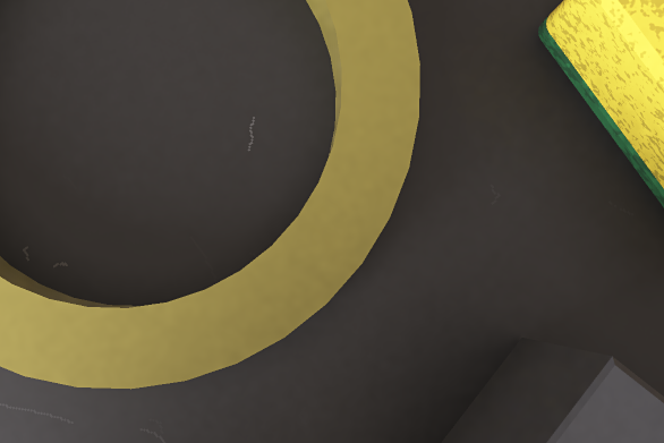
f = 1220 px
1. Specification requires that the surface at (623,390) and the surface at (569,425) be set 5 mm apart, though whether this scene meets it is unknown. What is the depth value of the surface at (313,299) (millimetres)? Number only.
204
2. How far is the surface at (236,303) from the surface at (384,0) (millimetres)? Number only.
57
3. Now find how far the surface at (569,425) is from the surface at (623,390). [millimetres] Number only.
9
